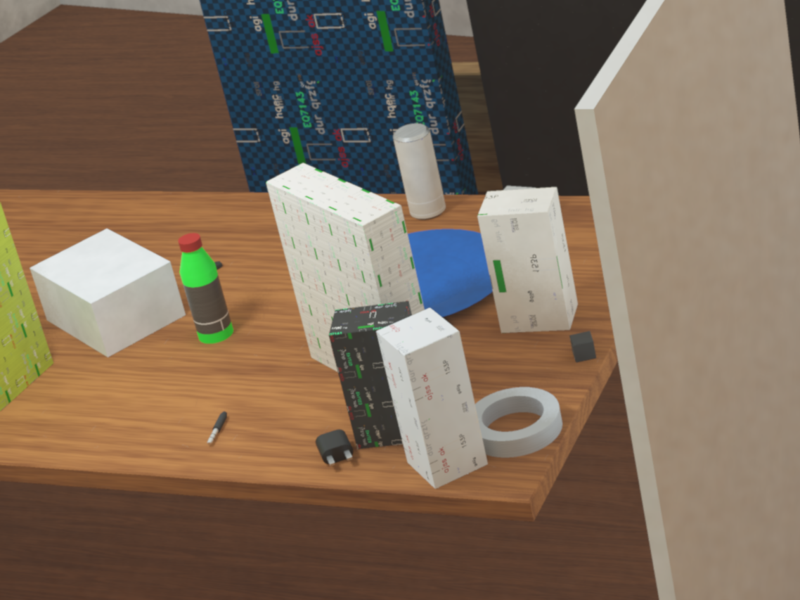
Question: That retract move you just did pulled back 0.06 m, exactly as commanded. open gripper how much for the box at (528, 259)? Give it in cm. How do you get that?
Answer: Distance ≈ 269.5 cm
Opposite edges: (488, 267), (568, 253)
Span in the image = √((568 - 488)² + (267 - 253)²) = 81 px
Focal length ≈ 2110 px
Physical span = distance · span in the image / focal length = 269.5 · 81 / 2110 = 10.3 cm
